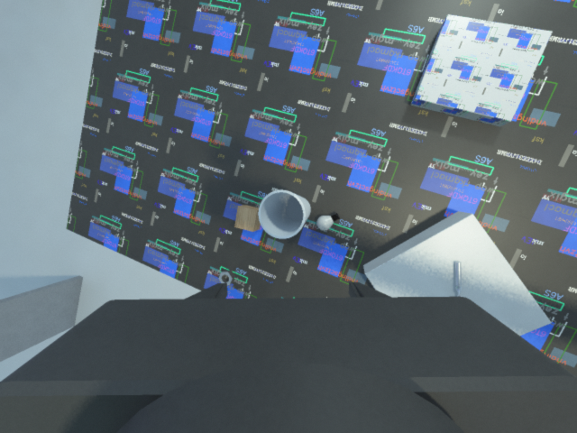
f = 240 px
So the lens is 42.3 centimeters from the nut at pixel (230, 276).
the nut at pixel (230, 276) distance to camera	42.3 centimeters
